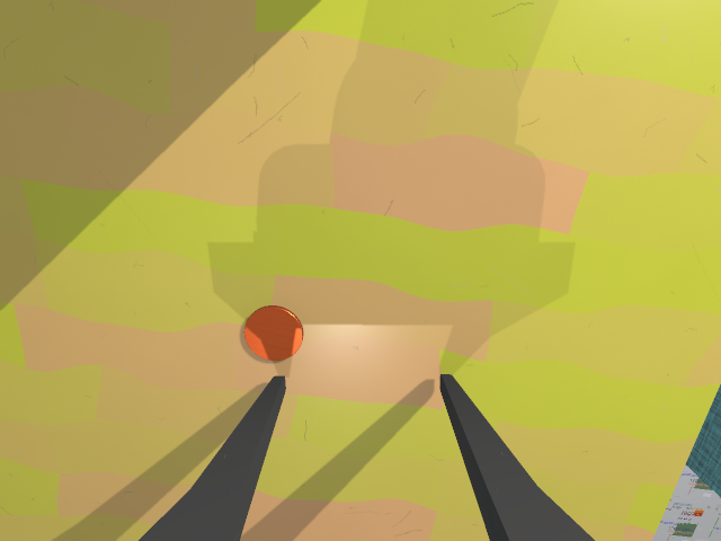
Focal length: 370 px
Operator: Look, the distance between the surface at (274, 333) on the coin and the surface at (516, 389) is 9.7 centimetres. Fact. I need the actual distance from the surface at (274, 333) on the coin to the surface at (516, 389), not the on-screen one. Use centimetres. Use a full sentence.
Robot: The vector from the surface at (274, 333) on the coin to the surface at (516, 389) has a length of 9.7 centimetres.
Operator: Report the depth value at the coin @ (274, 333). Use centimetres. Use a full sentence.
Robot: The distance from the camera to the coin @ (274, 333) is 13.8 centimetres.
